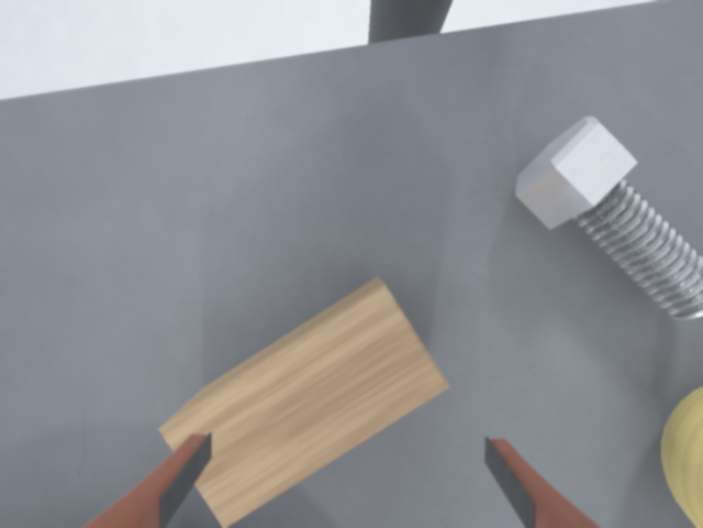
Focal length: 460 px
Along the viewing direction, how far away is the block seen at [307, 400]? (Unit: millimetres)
130mm

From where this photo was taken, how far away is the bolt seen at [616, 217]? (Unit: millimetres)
144mm

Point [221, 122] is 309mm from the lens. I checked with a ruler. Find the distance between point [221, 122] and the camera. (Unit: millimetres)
309mm

